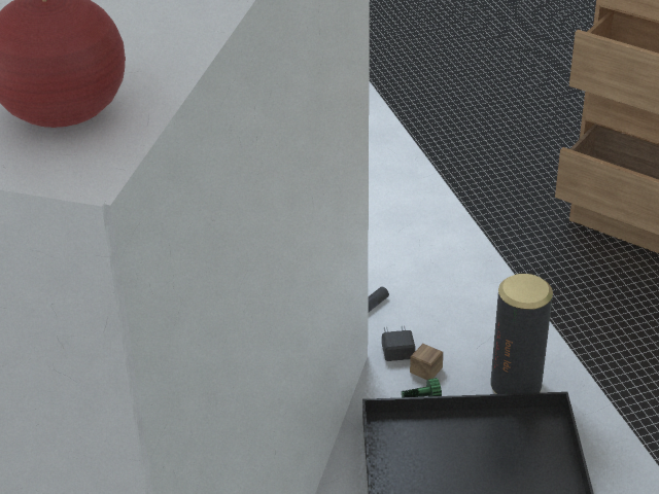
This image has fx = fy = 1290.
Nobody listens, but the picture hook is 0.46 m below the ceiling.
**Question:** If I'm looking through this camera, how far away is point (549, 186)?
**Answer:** 3.22 m

